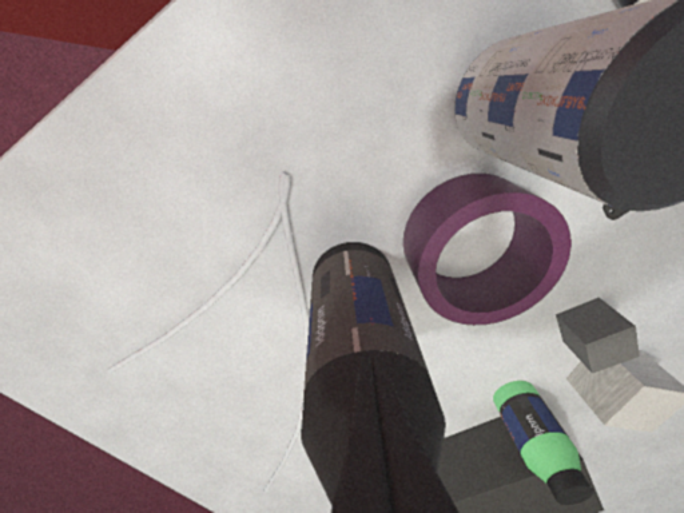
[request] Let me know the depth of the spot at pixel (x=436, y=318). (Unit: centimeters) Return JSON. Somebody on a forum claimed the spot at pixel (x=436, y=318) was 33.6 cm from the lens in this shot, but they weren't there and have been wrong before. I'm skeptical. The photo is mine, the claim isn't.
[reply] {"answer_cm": 28.8}
